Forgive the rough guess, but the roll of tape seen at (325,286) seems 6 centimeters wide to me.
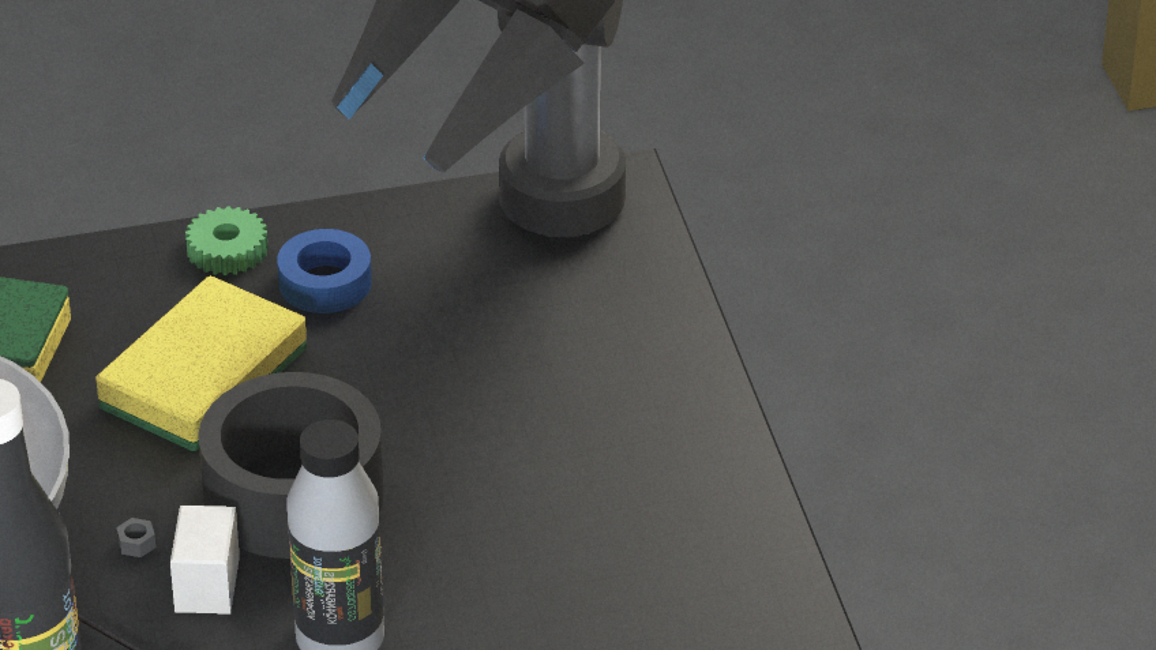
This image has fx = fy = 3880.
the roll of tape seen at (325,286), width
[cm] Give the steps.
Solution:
Depth ≈ 227.9 cm
Opposite edges: (279, 273), (370, 268)
Span in the image = √((370 - 279)² + (273 - 268)²) = 91 px
Actual span = depth × span in the image / focal length = 227.9 × 91 / 3880 = 5.3 cm
